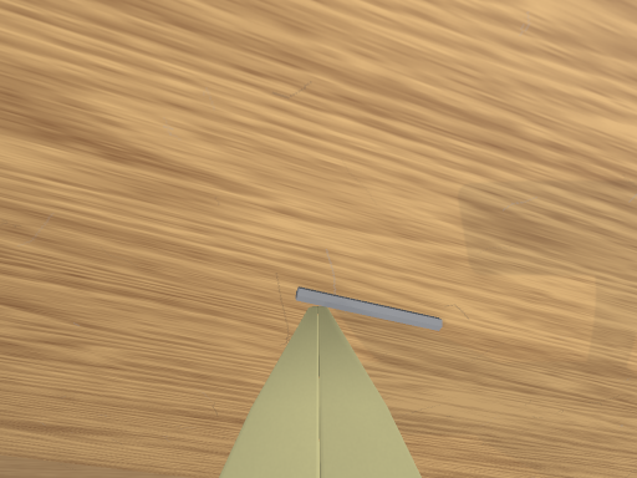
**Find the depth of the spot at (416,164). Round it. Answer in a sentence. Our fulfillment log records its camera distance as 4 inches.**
No need to estimate: it's 4 inches.

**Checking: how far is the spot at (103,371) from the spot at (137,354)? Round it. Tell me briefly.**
1 inch

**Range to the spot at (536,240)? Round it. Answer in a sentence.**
The camera is 5 inches from the spot at (536,240).

